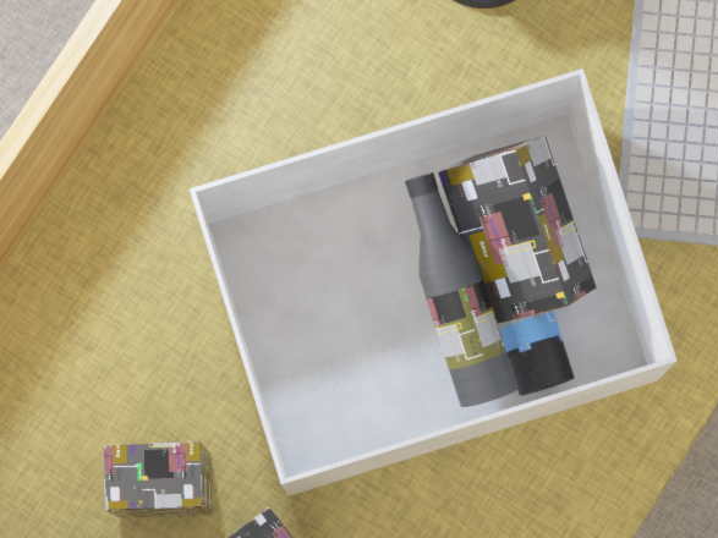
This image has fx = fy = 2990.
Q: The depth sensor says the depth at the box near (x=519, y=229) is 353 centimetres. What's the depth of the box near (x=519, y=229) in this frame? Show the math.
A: Depth ≈ 353.0 cm (given)
Answer: 353.0 cm
